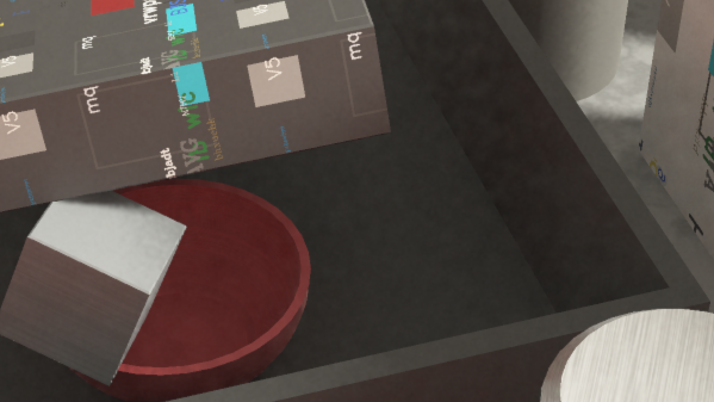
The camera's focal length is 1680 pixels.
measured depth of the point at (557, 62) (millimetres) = 640
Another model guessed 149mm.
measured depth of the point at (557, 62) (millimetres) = 640
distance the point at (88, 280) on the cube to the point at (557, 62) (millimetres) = 240
